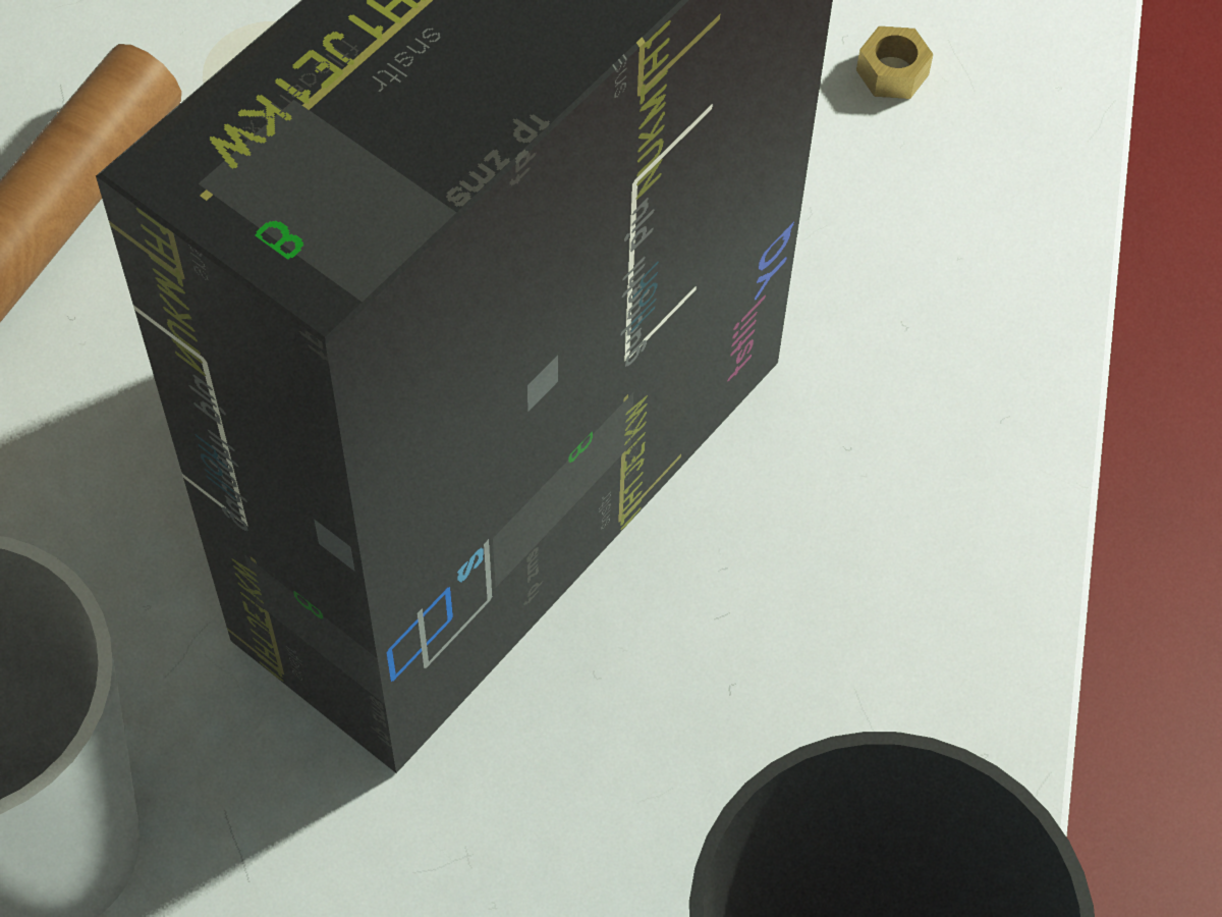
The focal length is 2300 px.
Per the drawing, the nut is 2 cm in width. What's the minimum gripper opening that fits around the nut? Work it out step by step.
True size = 2.0 cm (given)
There's nothing to calculate: the width is 2.0 cm.
